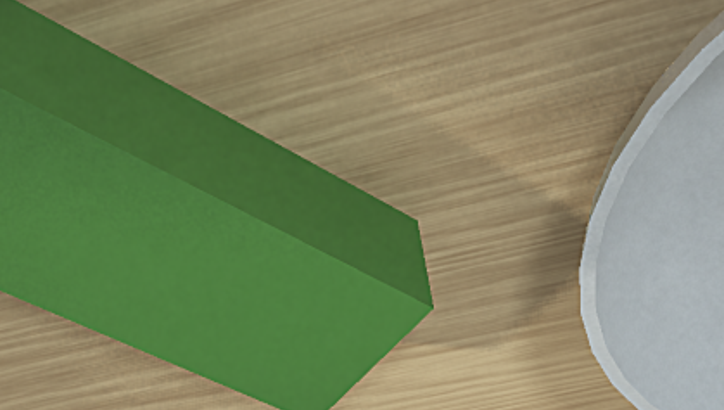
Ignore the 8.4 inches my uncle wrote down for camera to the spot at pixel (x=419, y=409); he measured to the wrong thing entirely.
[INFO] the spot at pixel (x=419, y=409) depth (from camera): 10.1 inches
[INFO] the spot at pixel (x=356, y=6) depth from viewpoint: 7.1 inches
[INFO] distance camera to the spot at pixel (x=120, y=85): 6.9 inches
